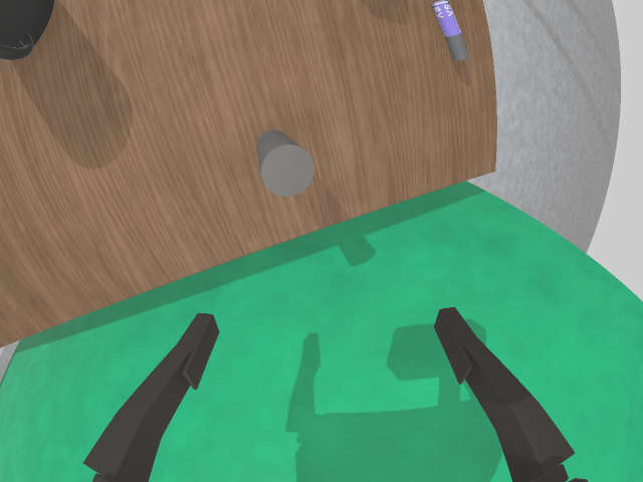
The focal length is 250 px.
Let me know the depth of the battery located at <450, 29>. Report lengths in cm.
16.2 centimeters
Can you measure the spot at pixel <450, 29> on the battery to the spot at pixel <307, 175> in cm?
21.4 centimeters
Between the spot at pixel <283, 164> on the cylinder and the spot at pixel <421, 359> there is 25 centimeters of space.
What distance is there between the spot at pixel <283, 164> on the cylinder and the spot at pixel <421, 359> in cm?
25 centimeters
